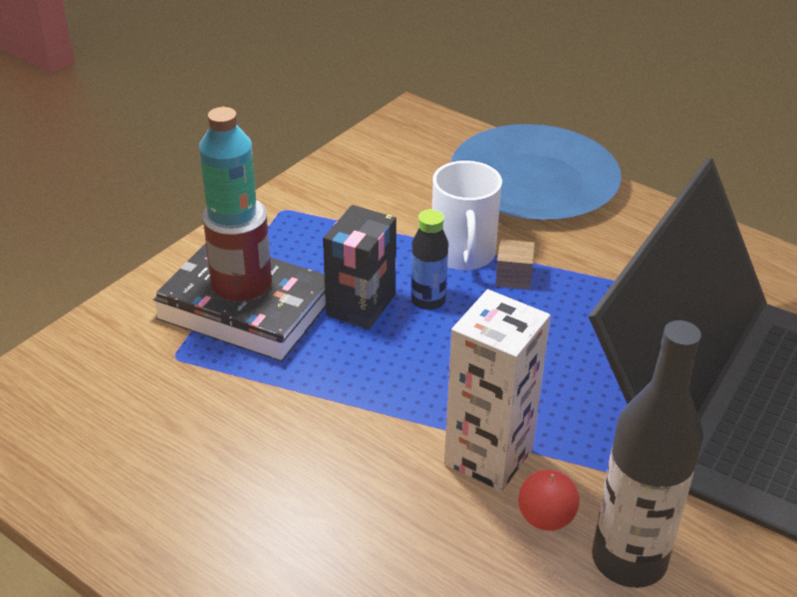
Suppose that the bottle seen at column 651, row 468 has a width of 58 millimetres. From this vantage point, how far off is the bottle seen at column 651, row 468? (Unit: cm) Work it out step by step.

Actual span ≈ 5.8 cm (given)
Endpoints: (613, 442), (696, 464)
Span in the image = √((696 − 613)² + (464 − 442)²) = 86 px
Focal length ≈ 1120 px
Distance from the camera = focal length × actual span ÷ span in the image = 1120 × 5.8 ÷ 86 = 75.5 cm
